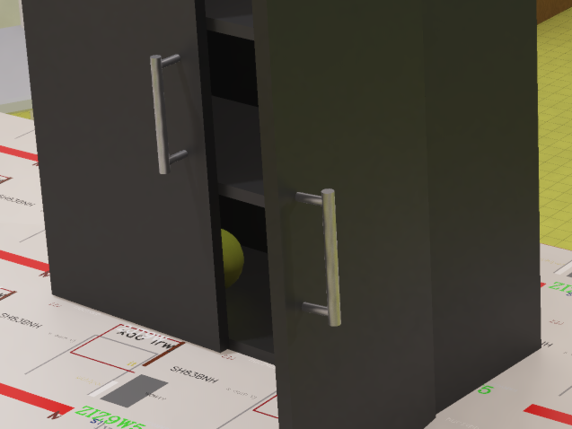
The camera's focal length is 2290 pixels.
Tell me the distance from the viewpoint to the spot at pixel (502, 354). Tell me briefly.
That's 2.3 m.
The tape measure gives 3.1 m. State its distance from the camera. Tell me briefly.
The camera is 3.1 m from the spot at pixel (502, 354).
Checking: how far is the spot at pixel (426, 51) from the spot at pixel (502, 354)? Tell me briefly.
It comes to 0.5 m.
